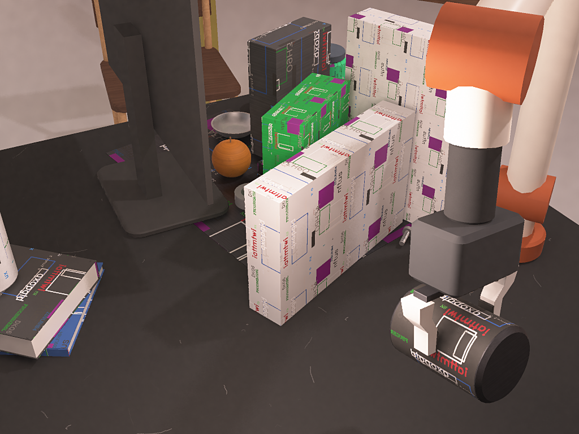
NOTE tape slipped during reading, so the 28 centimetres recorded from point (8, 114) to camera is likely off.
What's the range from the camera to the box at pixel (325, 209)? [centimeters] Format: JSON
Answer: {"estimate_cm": 85.2}
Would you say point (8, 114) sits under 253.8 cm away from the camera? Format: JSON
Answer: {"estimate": false}
